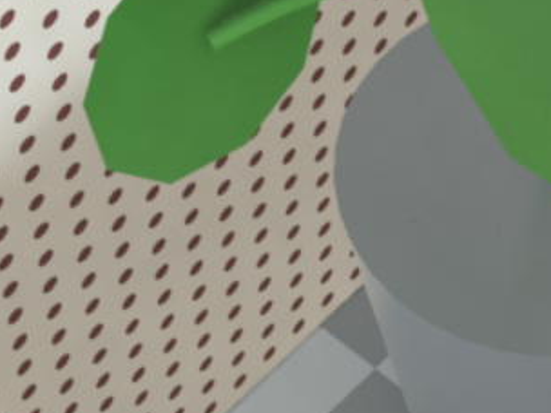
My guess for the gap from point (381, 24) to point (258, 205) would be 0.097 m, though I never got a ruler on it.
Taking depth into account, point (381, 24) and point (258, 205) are 0.072 m apart.
